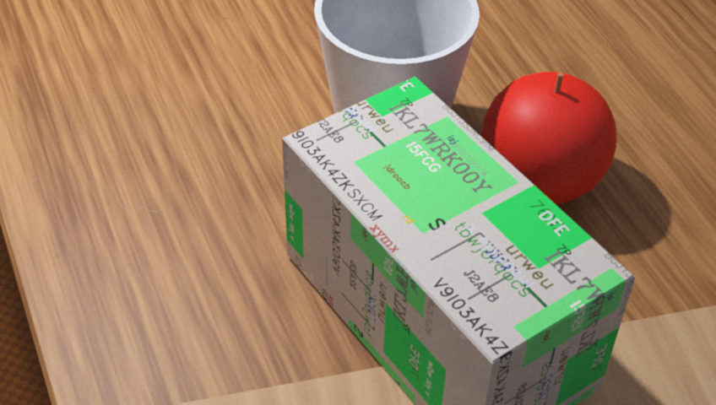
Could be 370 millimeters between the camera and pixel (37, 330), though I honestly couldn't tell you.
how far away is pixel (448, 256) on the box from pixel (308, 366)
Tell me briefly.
Roughly 92 millimeters in a straight line.
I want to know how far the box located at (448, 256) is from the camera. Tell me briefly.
417 millimeters from the camera.
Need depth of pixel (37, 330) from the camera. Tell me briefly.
Maybe 484 millimeters.
